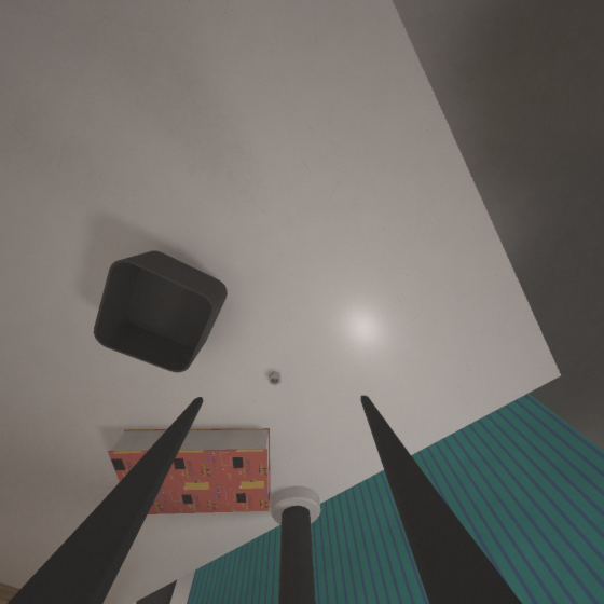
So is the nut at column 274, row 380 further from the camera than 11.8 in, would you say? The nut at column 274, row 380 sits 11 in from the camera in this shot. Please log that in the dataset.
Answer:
No
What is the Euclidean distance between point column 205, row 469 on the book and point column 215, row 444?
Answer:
1.5 in
